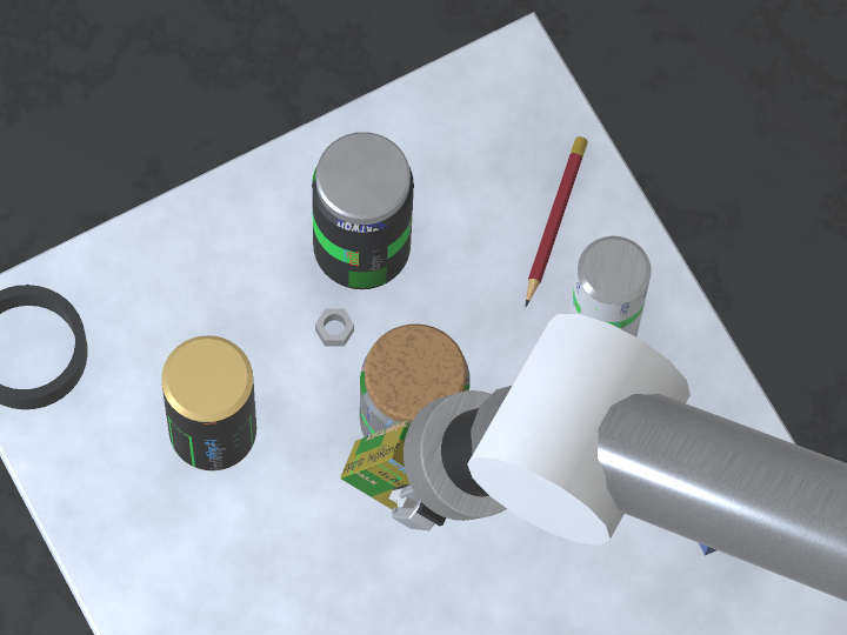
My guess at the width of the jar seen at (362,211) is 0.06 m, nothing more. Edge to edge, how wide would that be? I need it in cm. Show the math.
Depth ≈ 256.3 cm
Edges: (313, 210), (412, 210)
Apparent size = 412 - 313 = 99 px
Focal length ≈ 3520 px
True size = depth · apparent size / focal length = 256.3 · 99 / 3520 = 7.2 cm
